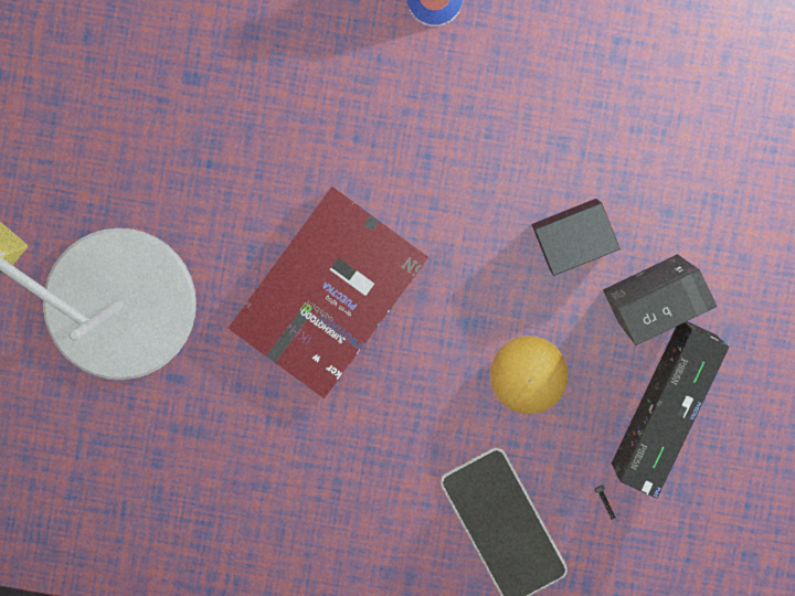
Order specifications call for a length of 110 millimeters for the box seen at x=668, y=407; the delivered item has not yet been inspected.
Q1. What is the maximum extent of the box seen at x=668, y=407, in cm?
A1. 17 centimetres end to end.

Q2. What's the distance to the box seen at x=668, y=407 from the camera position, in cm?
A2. Approximately 192 centimetres.

